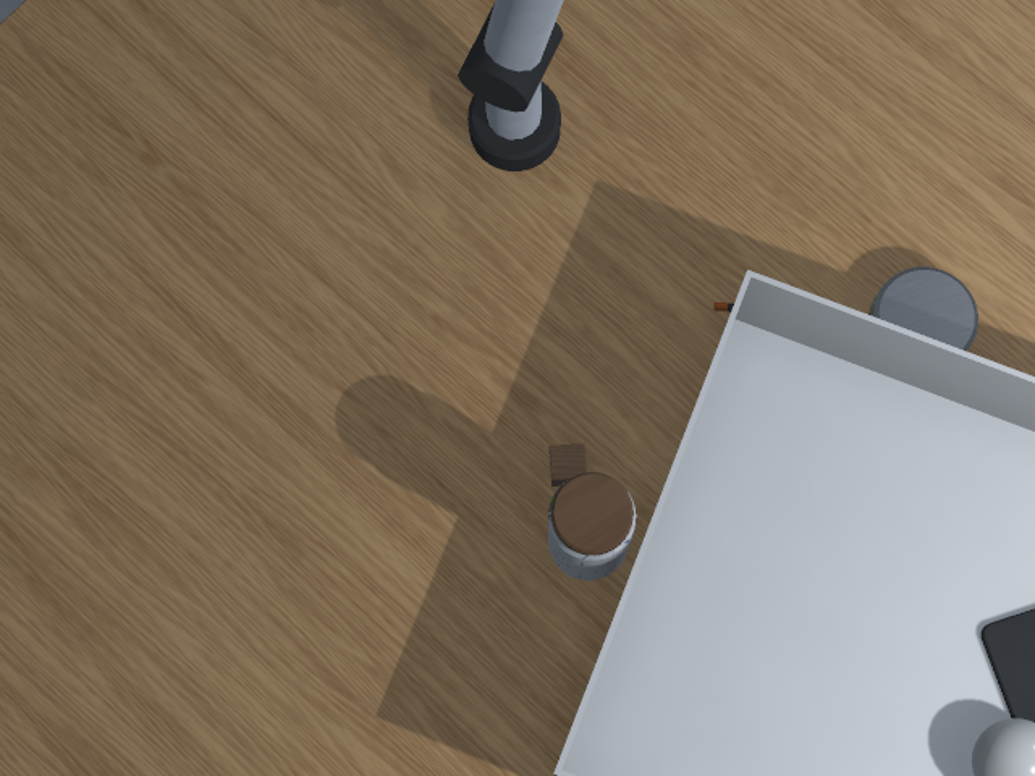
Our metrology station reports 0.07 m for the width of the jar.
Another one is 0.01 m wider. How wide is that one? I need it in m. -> 0.08 m
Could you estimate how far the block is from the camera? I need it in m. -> 1.51 m
